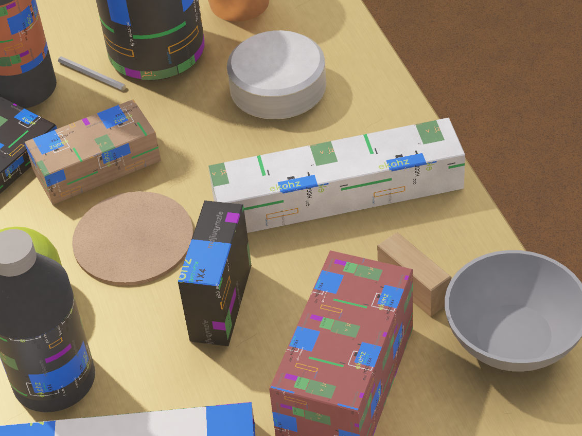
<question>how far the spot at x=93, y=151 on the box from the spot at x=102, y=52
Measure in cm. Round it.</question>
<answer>17</answer>
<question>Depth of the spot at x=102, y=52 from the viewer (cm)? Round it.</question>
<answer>123</answer>
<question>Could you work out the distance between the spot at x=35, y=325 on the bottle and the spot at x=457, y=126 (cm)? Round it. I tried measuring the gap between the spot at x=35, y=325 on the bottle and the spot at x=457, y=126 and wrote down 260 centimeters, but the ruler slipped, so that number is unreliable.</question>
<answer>157</answer>
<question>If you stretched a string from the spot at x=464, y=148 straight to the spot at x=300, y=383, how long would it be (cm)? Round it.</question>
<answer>150</answer>
